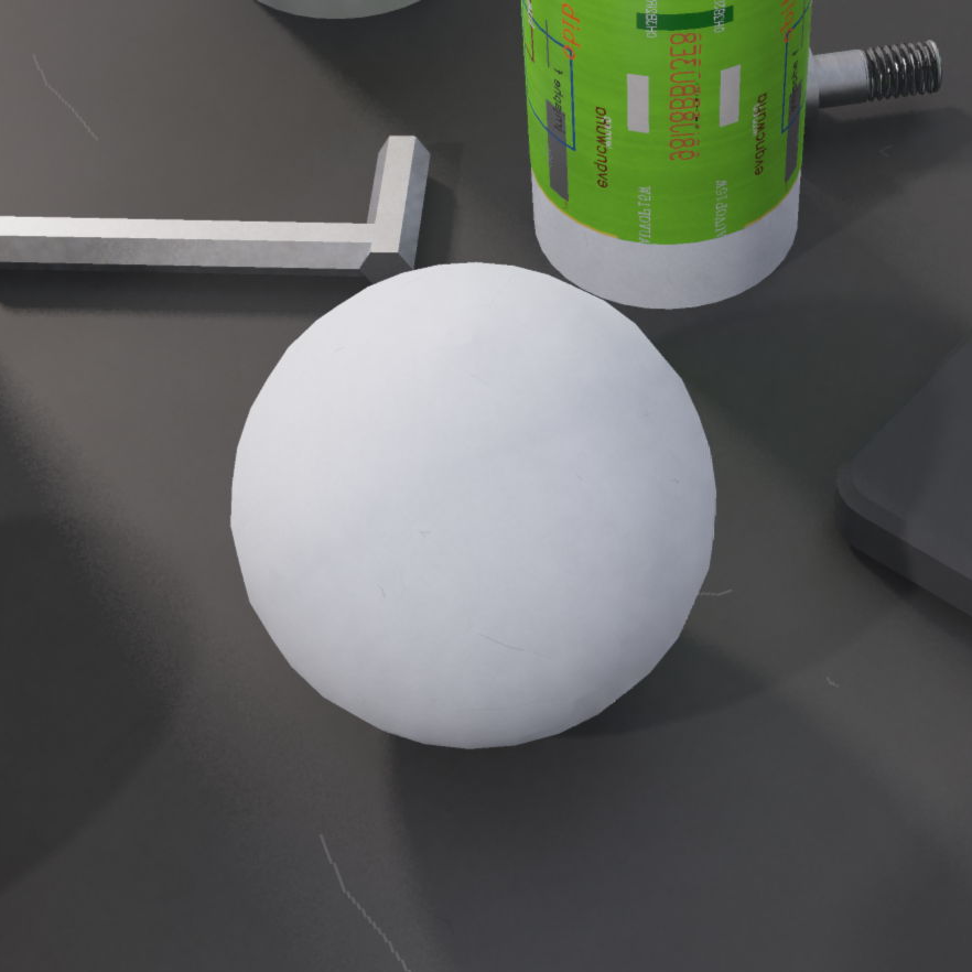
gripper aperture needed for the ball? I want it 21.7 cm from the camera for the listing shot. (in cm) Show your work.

Distance ≈ 29.9 cm
Endpoints: (253, 406), (692, 606)
Size in pixels = √((692 - 253)² + (606 - 406)²) = 482 px
Focal length ≈ 2250 px
True size = distance × size in pixels / focal length = 29.9 × 482 / 2250 = 6.4 cm
